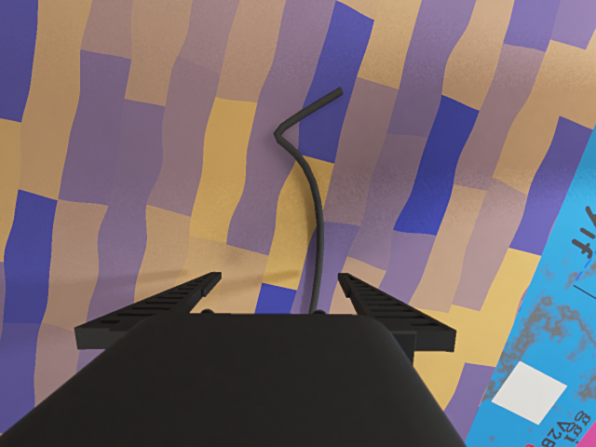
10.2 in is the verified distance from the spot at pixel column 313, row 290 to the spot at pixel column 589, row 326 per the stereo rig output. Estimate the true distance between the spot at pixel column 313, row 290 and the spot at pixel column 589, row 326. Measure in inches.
10.2
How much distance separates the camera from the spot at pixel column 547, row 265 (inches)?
7.3
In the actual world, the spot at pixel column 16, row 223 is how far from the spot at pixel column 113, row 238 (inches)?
2.8
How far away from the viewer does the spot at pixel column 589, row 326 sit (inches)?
7.7
